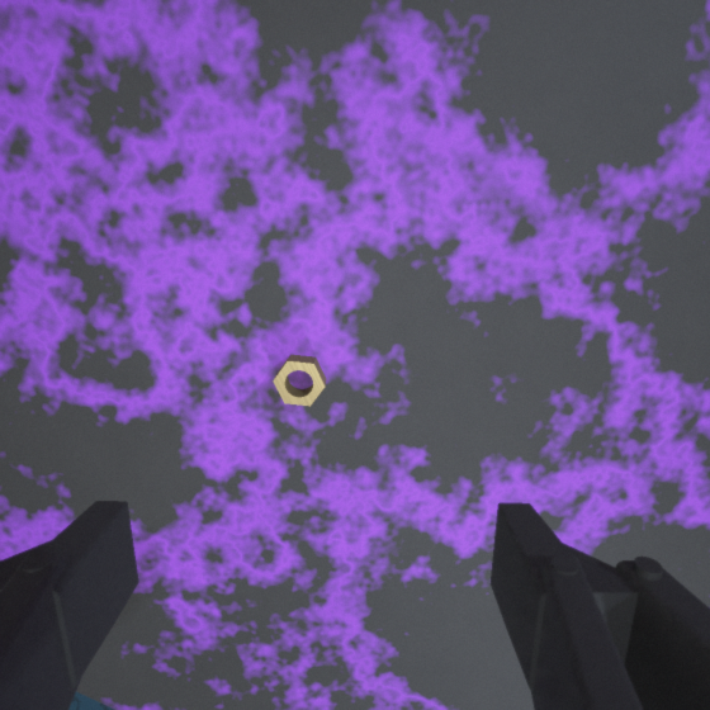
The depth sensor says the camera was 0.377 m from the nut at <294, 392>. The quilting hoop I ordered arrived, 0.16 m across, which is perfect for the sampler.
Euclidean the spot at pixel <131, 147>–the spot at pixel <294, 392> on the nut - 0.202 m
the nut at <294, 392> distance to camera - 0.377 m
